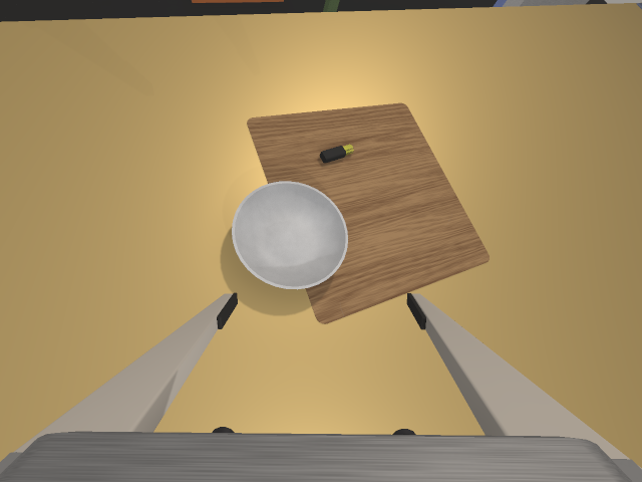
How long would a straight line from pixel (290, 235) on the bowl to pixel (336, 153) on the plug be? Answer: 14 cm
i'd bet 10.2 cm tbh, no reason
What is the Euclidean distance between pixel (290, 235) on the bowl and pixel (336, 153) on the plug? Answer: 14 cm
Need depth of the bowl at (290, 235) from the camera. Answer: 36 cm
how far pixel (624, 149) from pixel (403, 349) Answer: 70.1 cm
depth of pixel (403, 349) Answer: 34.9 cm
